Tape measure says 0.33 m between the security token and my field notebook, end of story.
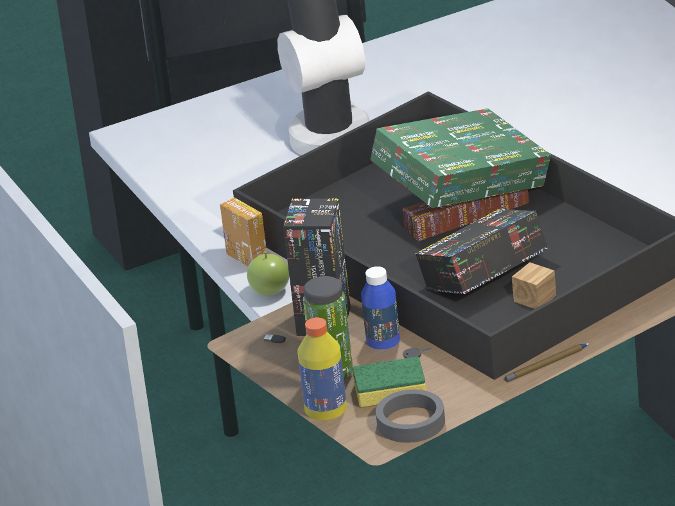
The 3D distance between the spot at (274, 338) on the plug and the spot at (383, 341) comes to 0.17 m.
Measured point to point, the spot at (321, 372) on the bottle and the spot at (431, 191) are 0.44 m apart.
